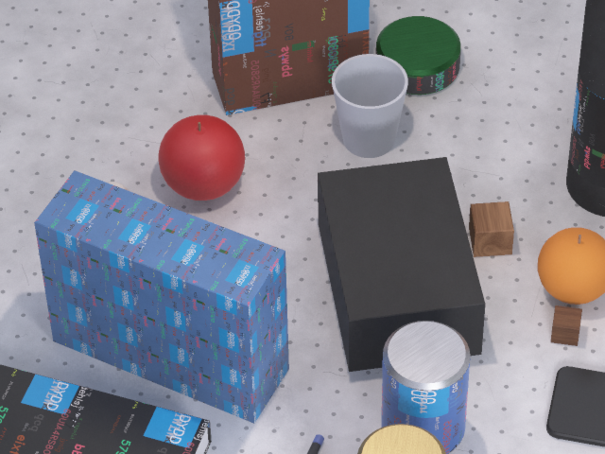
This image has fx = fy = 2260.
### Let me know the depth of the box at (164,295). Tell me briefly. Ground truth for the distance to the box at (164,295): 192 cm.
I'll go with the given 192 cm.

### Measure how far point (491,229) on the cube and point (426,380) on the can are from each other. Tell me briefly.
I get 25 cm.

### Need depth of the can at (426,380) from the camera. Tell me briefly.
189 cm from the camera.

